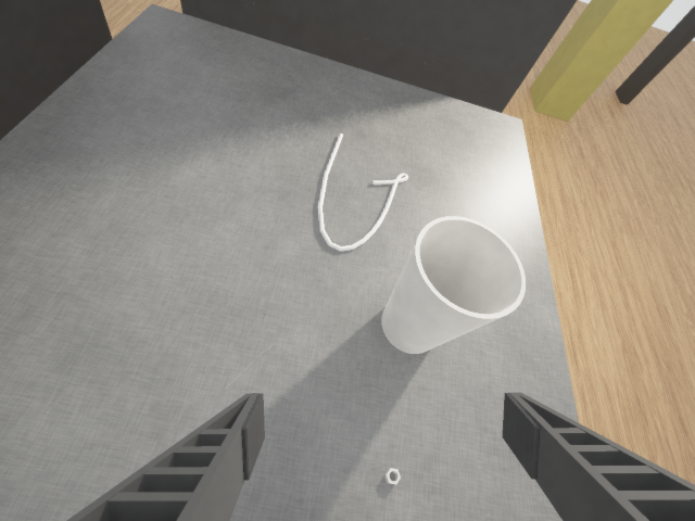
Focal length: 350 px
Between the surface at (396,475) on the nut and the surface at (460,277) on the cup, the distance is 16 cm.
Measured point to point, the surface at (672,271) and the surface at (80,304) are 235.1 cm apart.
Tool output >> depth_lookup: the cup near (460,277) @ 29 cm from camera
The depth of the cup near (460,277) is 29 cm.
